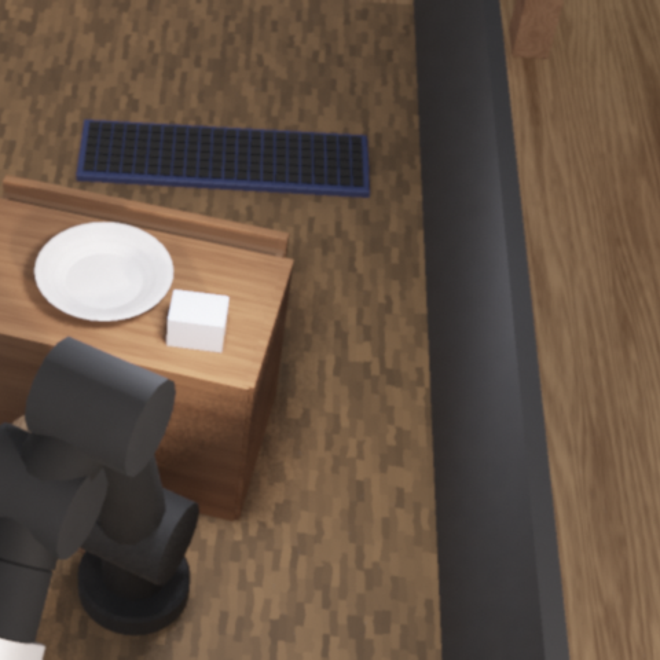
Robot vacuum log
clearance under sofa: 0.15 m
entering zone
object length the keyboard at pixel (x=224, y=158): 0.43 m
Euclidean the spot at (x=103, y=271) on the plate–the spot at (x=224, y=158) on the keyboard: 0.56 m
